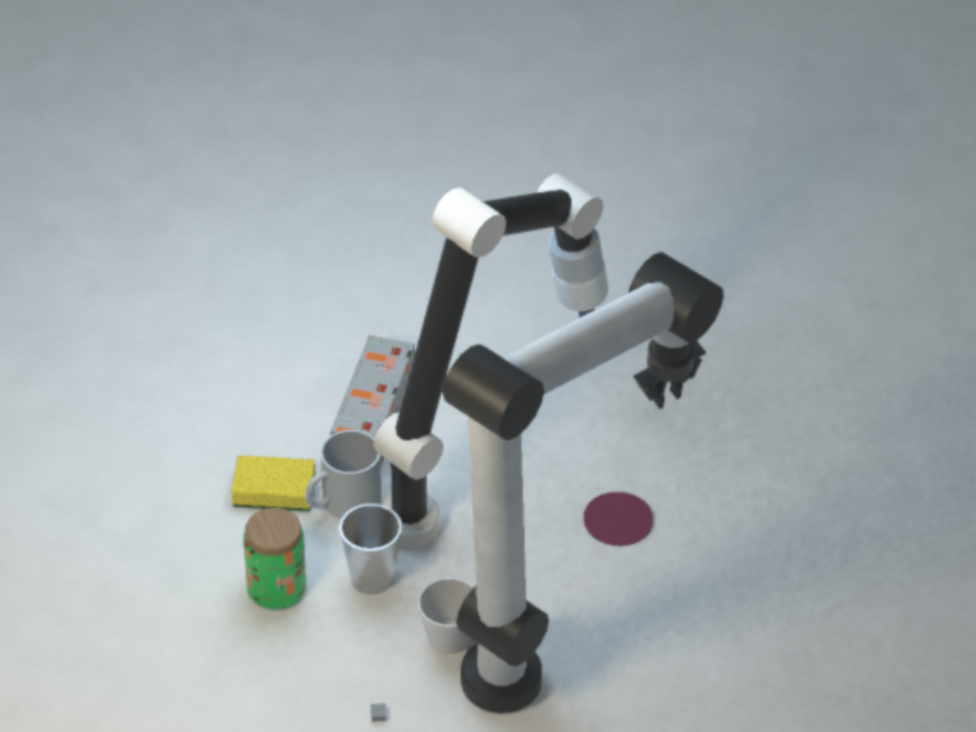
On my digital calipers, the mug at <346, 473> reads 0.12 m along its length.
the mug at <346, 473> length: 0.12 m
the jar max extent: 0.14 m
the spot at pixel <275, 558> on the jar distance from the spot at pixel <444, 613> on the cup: 0.24 m
